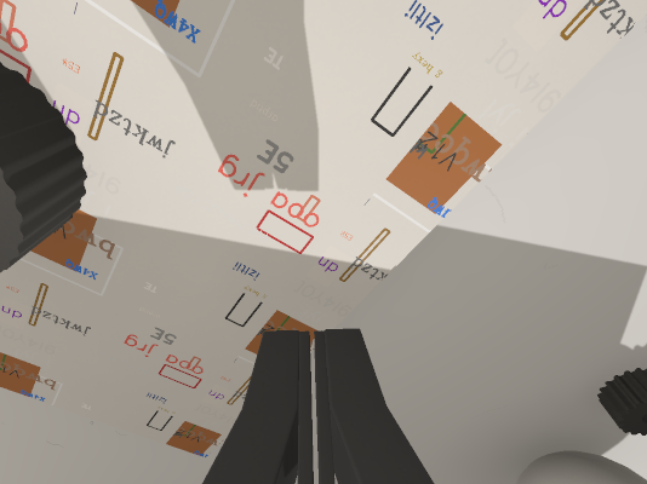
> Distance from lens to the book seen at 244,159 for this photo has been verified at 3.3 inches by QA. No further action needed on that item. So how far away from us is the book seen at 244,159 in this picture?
Using the given value, 3.3 inches.
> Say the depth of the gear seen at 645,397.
The depth is 5.1 inches.
